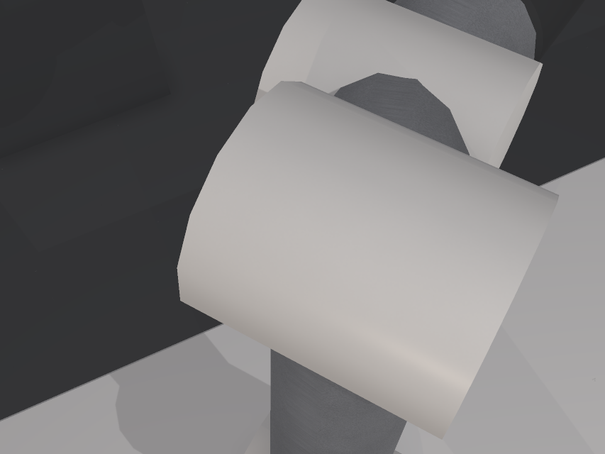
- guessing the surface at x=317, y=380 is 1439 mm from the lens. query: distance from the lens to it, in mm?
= 298
